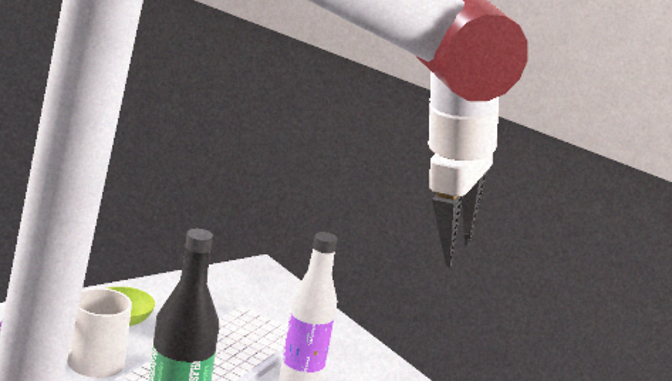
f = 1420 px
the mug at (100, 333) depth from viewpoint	1.87 m.
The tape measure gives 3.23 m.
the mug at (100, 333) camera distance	3.23 m.
